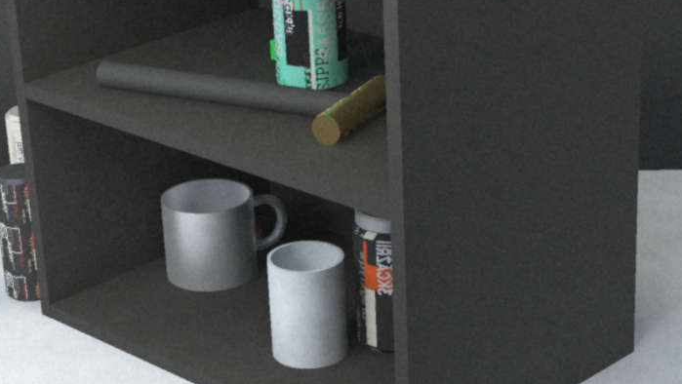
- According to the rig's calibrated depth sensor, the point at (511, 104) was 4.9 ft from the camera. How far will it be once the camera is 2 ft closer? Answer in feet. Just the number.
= 2.9
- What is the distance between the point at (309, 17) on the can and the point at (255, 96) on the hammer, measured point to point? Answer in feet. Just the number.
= 0.3
